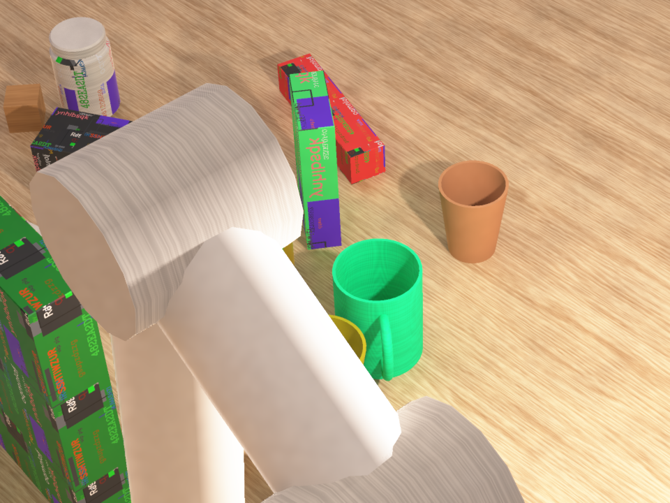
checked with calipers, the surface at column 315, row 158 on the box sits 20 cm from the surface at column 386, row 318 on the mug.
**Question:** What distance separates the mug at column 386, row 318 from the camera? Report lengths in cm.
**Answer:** The mug at column 386, row 318 sits 143 cm from the camera.

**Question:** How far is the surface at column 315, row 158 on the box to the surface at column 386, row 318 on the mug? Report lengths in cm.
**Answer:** From the surface at column 315, row 158 on the box to the surface at column 386, row 318 on the mug it is 20 cm.

